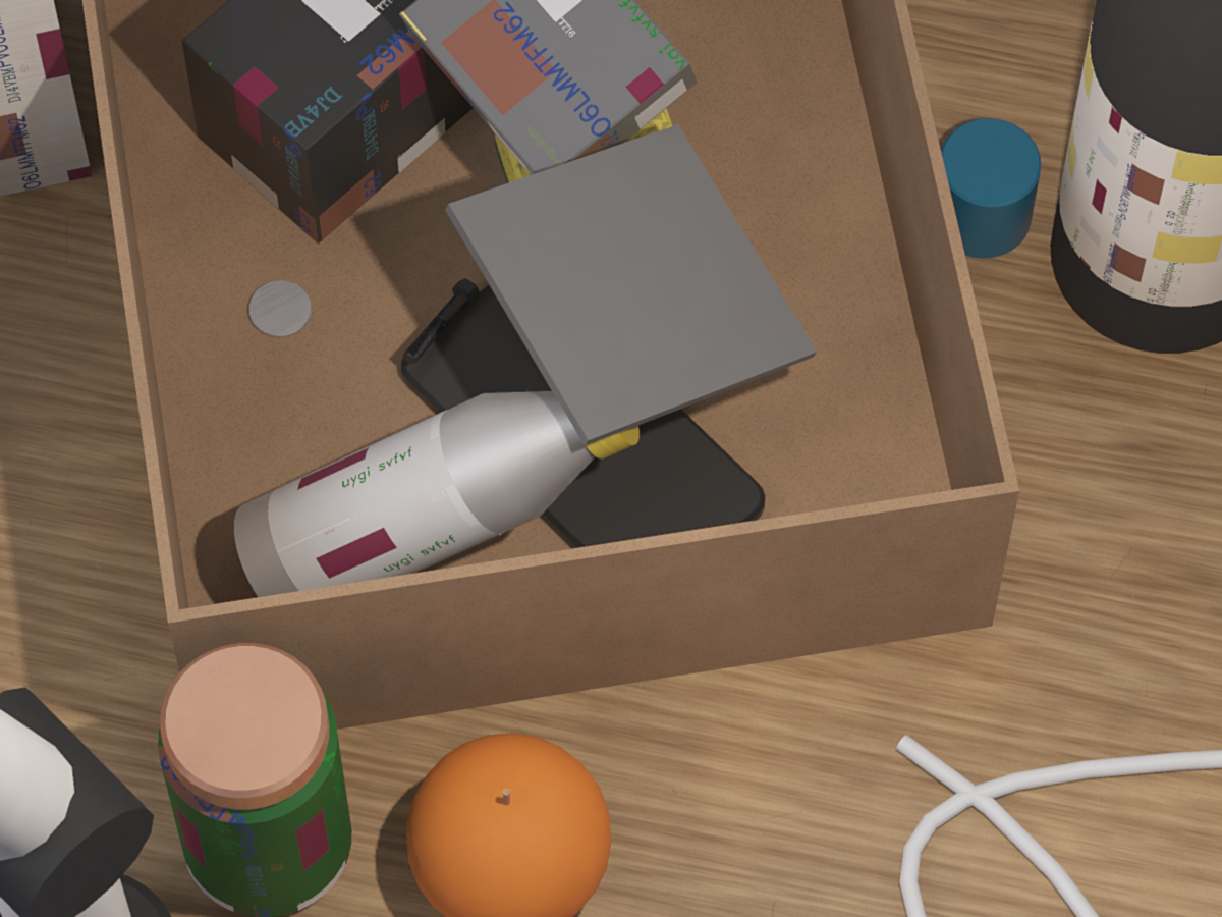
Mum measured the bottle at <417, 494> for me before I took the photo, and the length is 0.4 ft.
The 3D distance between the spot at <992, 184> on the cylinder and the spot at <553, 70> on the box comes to 0.5 ft.
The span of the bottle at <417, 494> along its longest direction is 0.4 ft.
